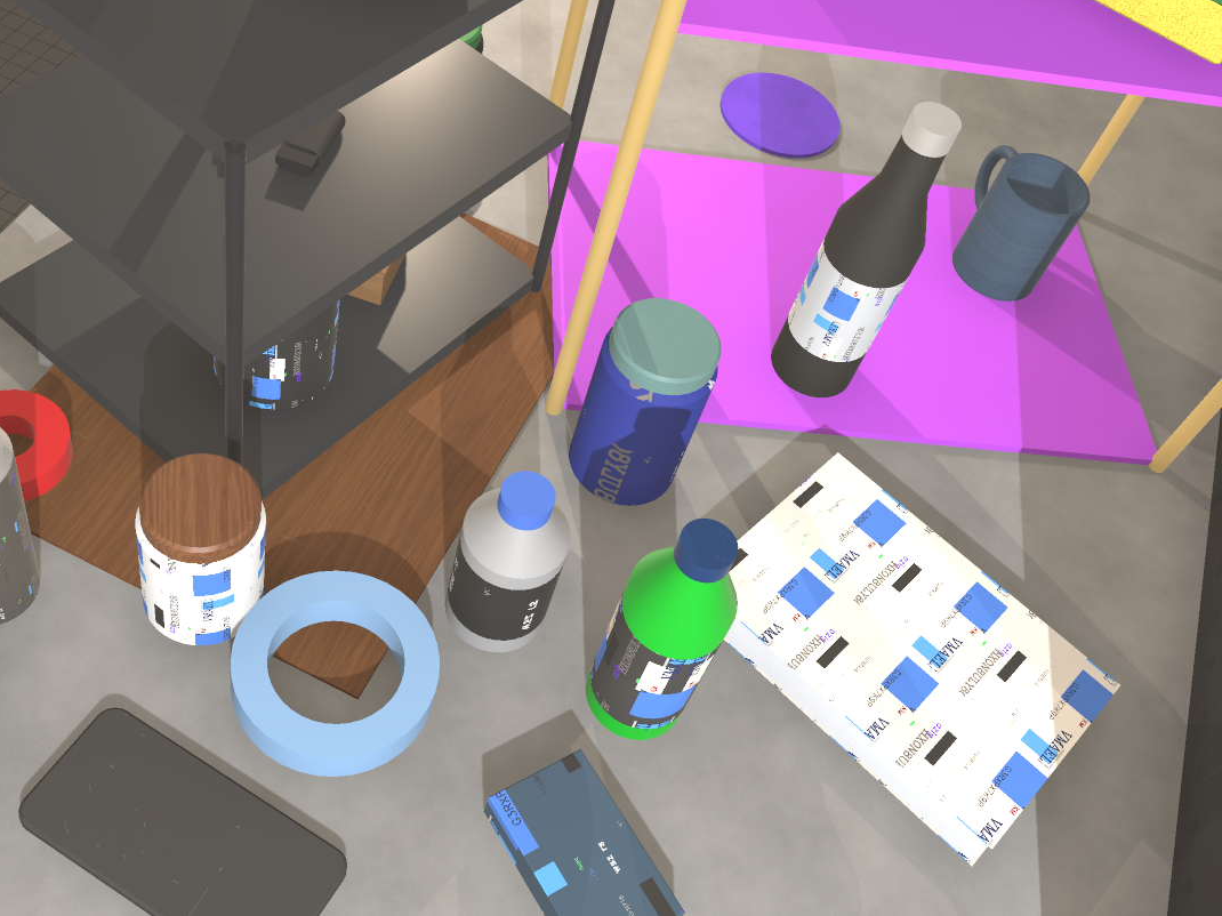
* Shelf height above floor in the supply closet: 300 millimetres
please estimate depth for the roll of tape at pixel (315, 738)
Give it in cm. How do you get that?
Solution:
Physical span ≈ 11.4 cm
Edges: (231, 673), (439, 673)
Apparent span = 439 − 231 = 208 px
Focal length ≈ 1390 px
Distance from the camera = focal length × physical span ÷ apparent span = 1390 × 11.4 ÷ 208 = 76.2 cm
